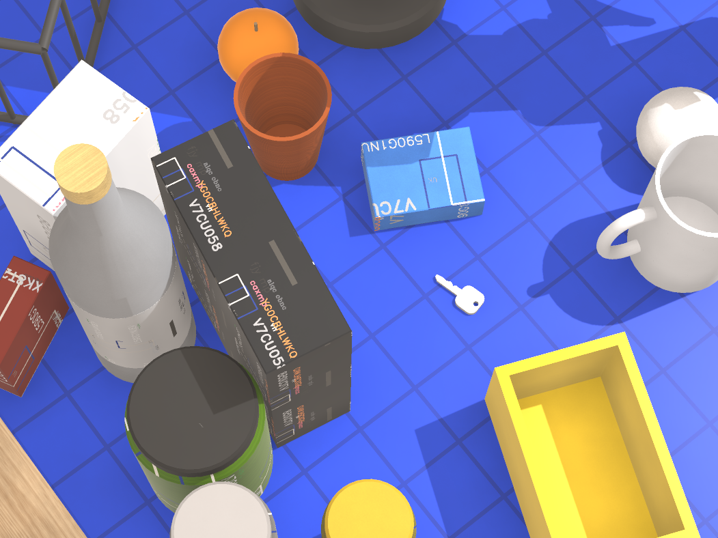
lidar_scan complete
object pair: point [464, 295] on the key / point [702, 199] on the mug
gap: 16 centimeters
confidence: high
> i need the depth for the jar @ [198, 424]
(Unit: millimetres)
794
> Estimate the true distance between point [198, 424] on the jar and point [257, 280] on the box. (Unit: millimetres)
80
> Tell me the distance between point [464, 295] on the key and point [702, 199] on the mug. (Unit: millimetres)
160
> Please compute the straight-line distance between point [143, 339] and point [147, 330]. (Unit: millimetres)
13
